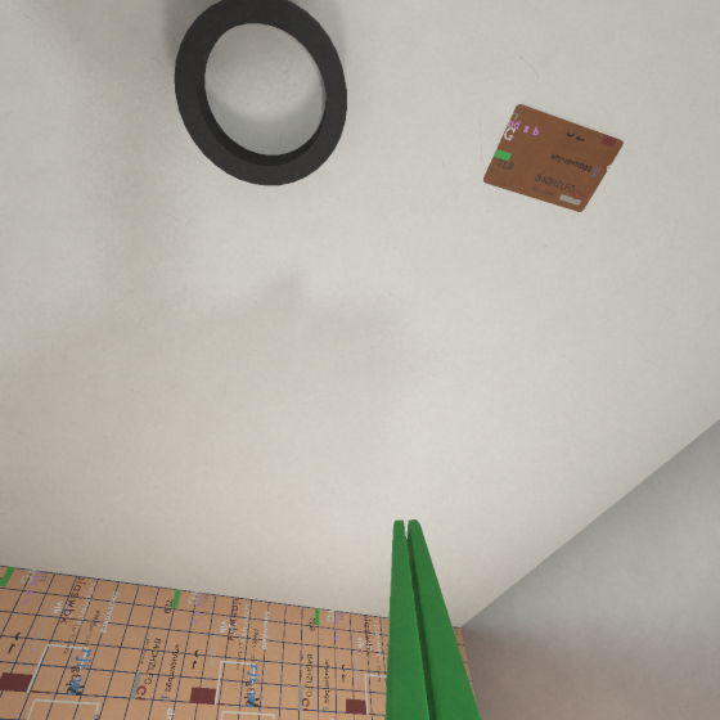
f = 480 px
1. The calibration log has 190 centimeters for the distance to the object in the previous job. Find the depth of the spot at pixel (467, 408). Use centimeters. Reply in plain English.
The distance between the lens and the spot at pixel (467, 408) is 49.8 centimeters.
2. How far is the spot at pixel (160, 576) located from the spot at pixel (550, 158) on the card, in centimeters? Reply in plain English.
A string stretched from the spot at pixel (550, 158) on the card to the spot at pixel (160, 576) would measure 69.2 centimeters.
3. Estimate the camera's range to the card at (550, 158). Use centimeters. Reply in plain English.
The card at (550, 158) is at a depth of 34.3 centimeters.
